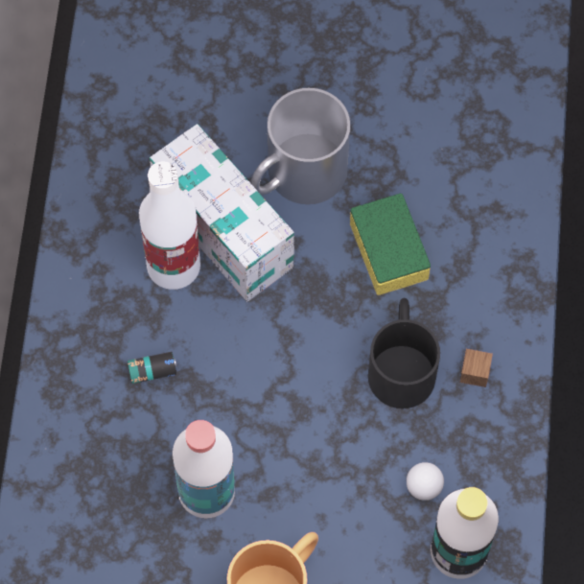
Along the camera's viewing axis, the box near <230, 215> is 234 centimetres out.
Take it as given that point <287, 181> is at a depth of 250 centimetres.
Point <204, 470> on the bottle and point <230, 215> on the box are 32 centimetres apart.
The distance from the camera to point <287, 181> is 250 centimetres.
